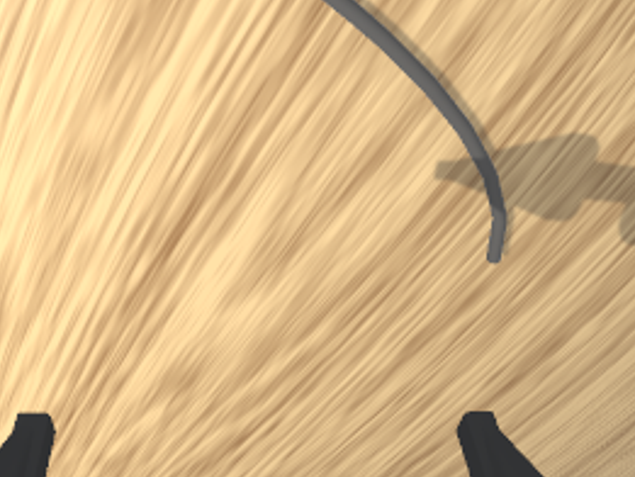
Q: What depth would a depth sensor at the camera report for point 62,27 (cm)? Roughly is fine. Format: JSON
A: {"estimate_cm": 16}
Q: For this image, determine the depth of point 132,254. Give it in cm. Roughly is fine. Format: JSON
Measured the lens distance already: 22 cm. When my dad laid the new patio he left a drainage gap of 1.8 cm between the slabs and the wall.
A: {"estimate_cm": 22}
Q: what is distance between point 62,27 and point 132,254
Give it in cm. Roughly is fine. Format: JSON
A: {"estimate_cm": 9}
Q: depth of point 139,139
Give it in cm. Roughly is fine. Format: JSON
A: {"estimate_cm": 19}
